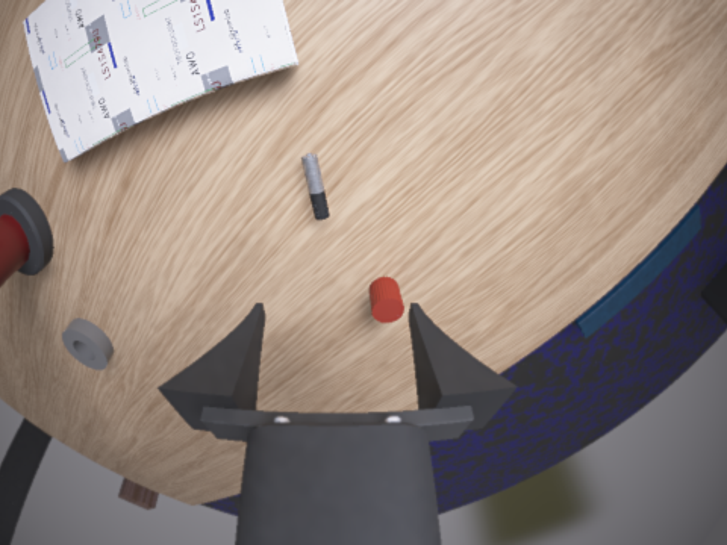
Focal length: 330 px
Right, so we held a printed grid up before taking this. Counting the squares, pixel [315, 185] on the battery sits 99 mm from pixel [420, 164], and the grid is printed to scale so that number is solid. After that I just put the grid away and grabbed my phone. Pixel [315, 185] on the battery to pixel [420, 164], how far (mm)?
99
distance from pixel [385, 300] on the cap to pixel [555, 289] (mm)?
247
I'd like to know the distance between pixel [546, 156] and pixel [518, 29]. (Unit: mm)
132
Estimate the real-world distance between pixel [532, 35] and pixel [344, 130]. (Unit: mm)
206
